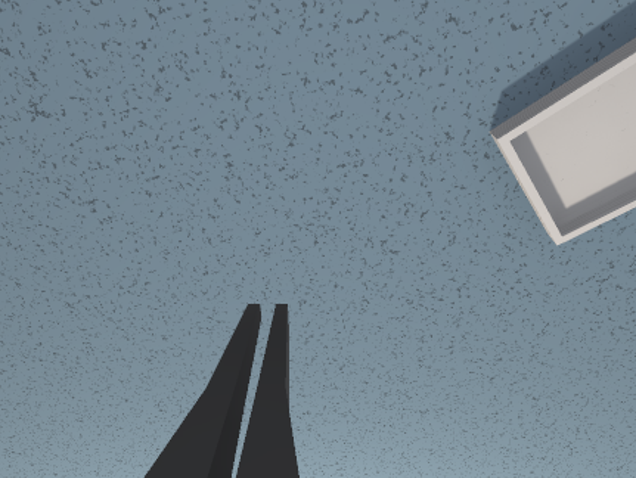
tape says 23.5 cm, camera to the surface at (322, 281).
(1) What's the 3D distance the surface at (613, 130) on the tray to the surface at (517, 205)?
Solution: 5.2 cm
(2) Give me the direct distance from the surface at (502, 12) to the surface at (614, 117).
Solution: 7.1 cm
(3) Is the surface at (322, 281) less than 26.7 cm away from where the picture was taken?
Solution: yep
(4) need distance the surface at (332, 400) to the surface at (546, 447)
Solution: 19.7 cm
